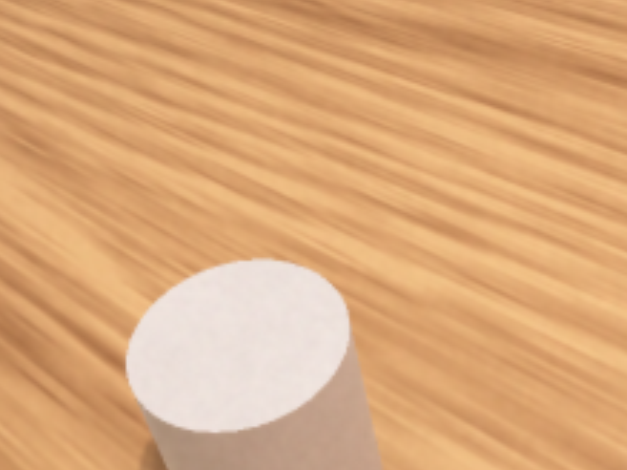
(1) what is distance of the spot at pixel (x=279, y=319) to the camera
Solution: 0.27 m
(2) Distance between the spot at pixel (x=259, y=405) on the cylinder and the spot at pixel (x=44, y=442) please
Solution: 0.11 m
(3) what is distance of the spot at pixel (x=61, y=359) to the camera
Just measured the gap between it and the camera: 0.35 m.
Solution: 0.35 m
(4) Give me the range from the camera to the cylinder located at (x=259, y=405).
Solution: 0.25 m
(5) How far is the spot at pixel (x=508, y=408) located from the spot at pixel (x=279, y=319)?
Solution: 0.08 m
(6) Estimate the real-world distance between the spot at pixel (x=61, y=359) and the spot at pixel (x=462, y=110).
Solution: 0.18 m
